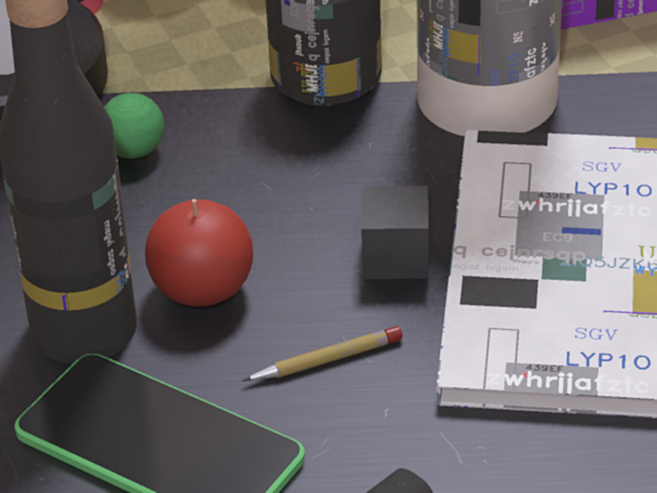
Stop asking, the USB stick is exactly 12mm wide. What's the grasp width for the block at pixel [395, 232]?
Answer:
37mm
